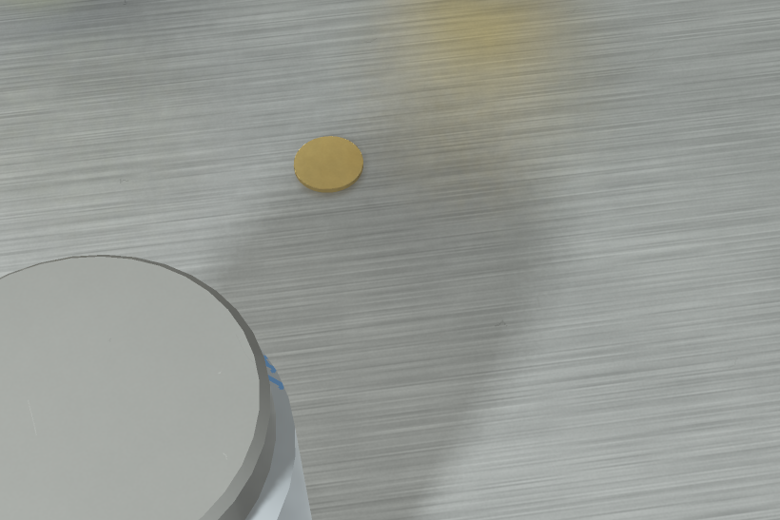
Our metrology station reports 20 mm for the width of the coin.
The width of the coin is 20 mm.
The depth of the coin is 434 mm.
